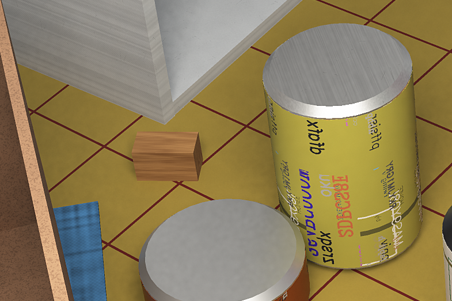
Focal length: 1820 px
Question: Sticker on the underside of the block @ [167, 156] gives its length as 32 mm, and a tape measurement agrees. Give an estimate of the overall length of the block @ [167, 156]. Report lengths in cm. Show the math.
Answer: Real span = 3.2 cm, as given
So the length is 3.2 cm.
